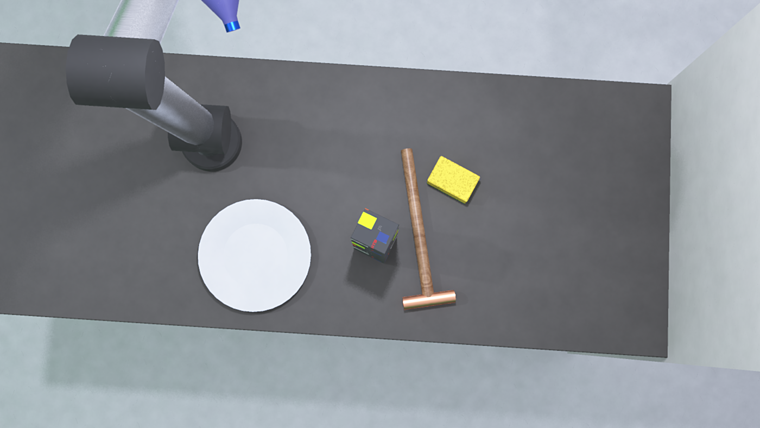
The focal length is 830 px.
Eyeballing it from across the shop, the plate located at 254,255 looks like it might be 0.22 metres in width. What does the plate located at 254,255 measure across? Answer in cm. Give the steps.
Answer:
Depth ≈ 176.7 cm
Endpoints: (198, 255), (310, 255)
Size in pixels = 310 − 198 = 112 px
Actual size = depth × size in pixels ÷ focal length = 176.7 × 112 ÷ 830 = 23.8 cm
